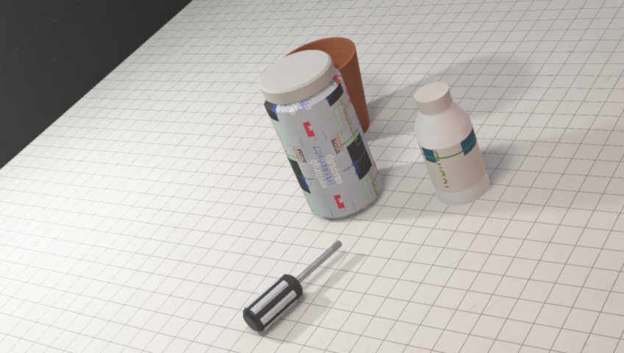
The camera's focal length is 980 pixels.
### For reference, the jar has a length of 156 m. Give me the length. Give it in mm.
About 156 millimetres, going by the photo. Is 156 m a typo?

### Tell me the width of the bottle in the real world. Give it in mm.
48 millimetres

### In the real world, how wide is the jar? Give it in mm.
71 millimetres

